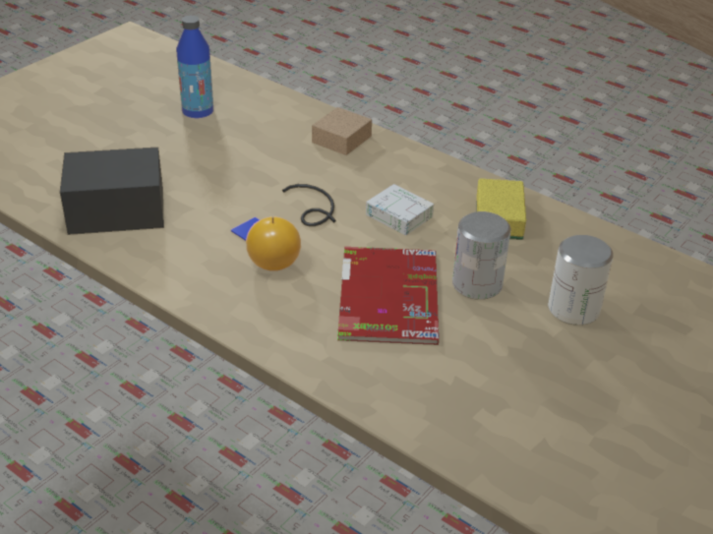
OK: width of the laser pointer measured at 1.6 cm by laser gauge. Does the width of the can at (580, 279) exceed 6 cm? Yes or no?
yes
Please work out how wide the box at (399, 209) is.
9 cm
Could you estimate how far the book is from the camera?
150 cm
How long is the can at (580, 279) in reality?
13 cm
